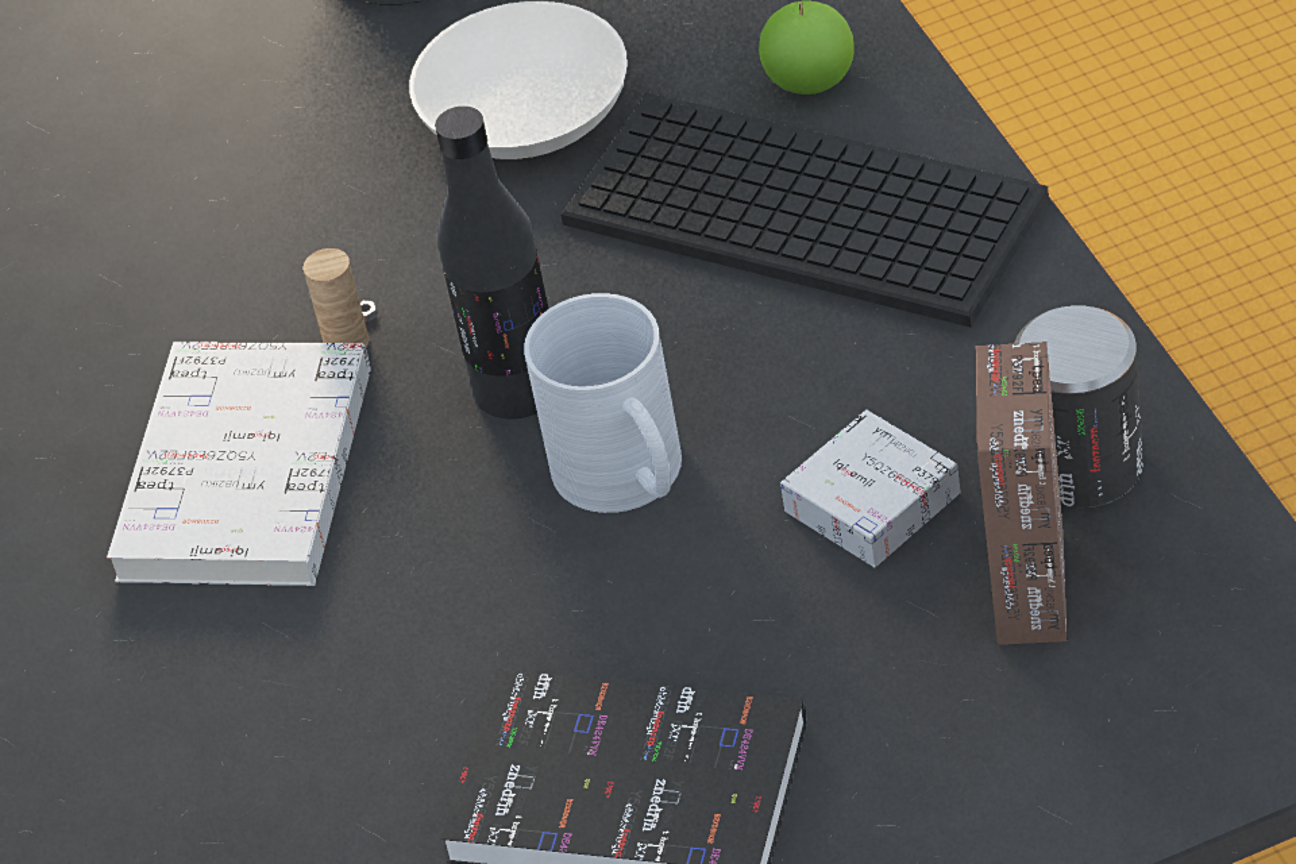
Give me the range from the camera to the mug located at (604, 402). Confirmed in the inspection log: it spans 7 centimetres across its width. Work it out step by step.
Physical size = 7.0 cm (your figure)
Edge pixels: (539, 415), (669, 390)
Apparent size = sqrt((669 - 539)^2 + (415 - 390)^2) = 132 px
Focal length ≈ 3940 px
Depth = focal length * physical size / apparent size = 3940 * 7.0 / 132 = 208.9 cm
